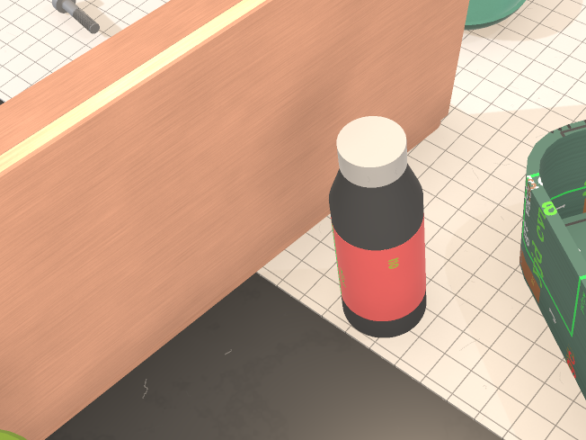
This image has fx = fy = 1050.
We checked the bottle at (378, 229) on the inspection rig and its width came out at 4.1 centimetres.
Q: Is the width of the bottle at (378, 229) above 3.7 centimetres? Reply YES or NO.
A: YES
